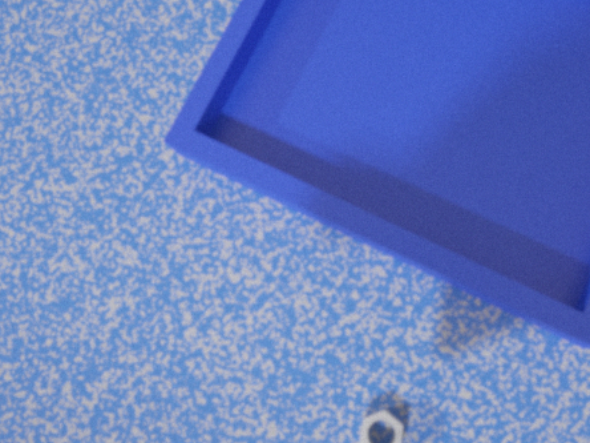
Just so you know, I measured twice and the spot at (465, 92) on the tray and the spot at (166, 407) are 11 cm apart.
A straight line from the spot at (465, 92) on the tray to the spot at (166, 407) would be 11 cm long.
